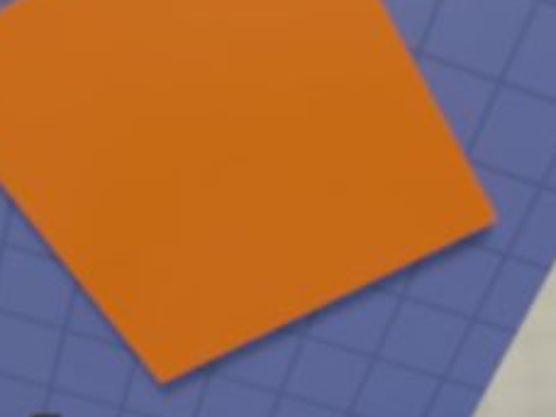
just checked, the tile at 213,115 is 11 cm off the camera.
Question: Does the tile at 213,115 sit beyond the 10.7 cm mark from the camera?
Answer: yes

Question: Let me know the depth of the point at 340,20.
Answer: 10.4 cm

